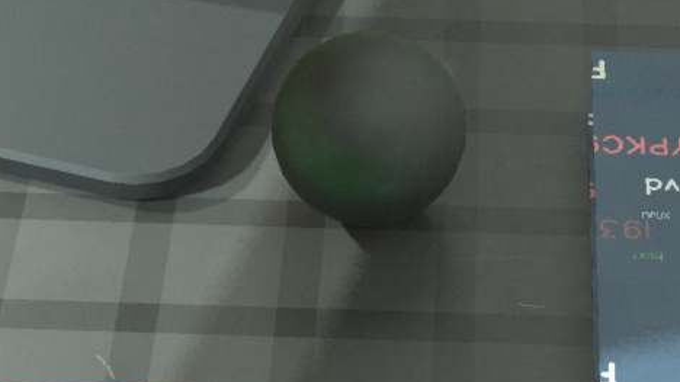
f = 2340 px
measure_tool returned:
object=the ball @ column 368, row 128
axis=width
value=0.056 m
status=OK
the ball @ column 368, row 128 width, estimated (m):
0.056
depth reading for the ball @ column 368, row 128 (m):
0.662
